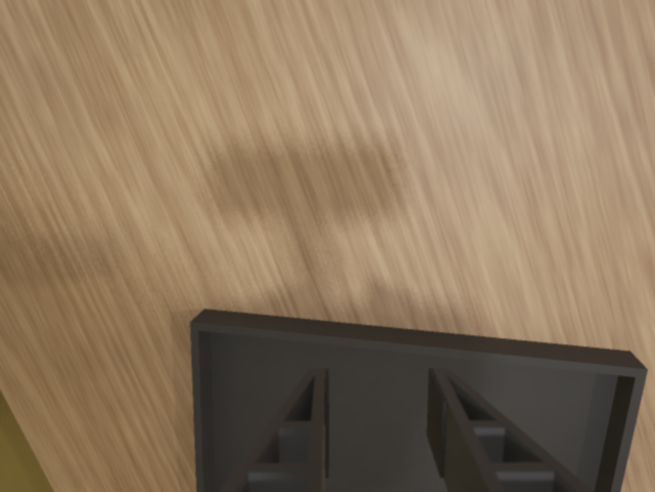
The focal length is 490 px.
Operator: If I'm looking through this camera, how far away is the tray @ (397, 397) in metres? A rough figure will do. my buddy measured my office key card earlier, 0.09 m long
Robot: 0.28
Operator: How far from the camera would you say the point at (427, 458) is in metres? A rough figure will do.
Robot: 0.29
